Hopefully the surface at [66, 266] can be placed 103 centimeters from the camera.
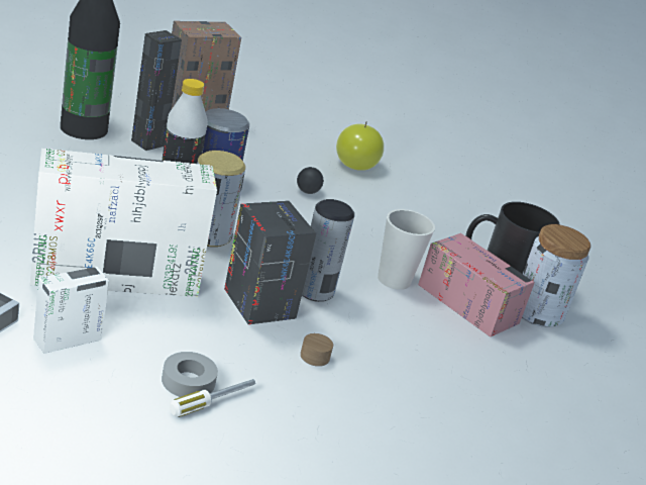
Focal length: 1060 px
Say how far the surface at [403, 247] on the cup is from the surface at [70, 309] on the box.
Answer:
47 centimeters
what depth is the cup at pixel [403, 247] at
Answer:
145 centimeters
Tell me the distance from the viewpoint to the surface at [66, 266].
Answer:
132 centimeters
